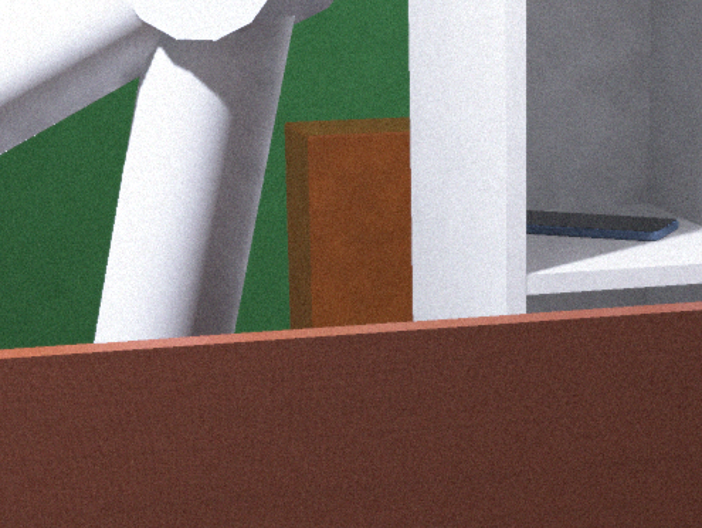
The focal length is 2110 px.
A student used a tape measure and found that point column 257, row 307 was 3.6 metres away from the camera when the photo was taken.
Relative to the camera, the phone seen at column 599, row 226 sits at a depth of 1.362 metres.
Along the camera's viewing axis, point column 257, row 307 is 3.6 metres out.
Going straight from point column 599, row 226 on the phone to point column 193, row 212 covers 0.473 metres.
